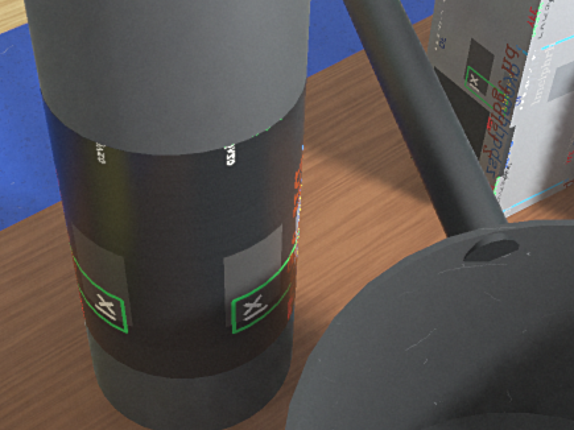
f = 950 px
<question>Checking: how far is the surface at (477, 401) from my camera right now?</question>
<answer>It's about 0.393 m away.</answer>
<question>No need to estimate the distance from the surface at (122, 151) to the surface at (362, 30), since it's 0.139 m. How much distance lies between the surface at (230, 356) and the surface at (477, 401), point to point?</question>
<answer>0.107 m</answer>
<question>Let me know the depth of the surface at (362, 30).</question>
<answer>The camera is 0.384 m from the surface at (362, 30).</answer>
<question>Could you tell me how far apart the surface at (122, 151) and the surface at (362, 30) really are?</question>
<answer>It's 0.139 m, as stated.</answer>
